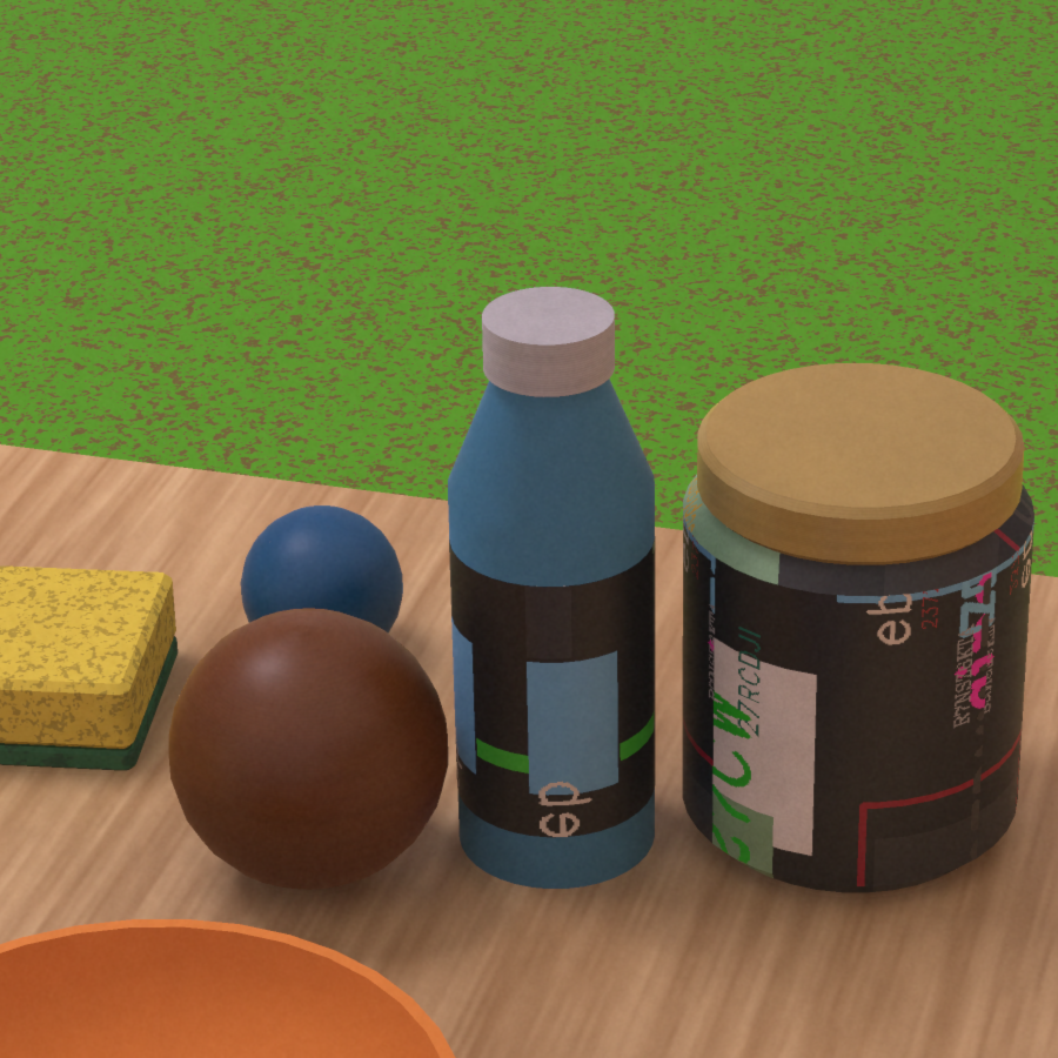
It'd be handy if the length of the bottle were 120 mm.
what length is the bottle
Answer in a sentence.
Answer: The span of the bottle along its longest direction is 146 mm.
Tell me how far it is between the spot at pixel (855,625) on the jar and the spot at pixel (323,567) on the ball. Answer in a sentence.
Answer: The 3D distance between the spot at pixel (855,625) on the jar and the spot at pixel (323,567) on the ball comes to 168 mm.
